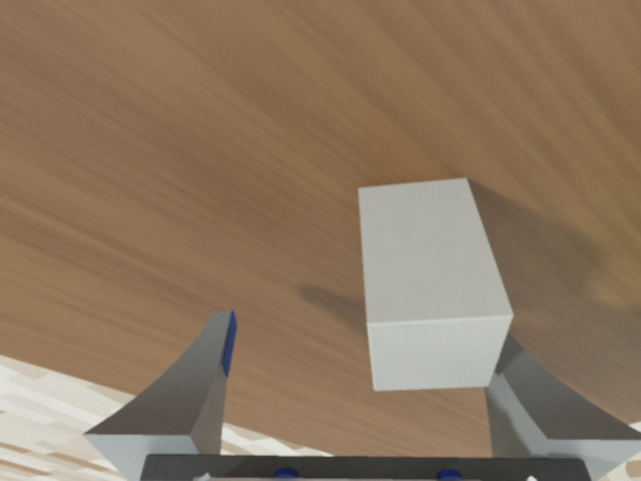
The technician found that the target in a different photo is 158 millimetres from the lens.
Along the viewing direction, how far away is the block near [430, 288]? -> 92 millimetres
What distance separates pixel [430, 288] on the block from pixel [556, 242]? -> 66 millimetres
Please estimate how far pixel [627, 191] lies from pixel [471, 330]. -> 69 millimetres
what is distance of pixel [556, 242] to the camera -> 133 millimetres
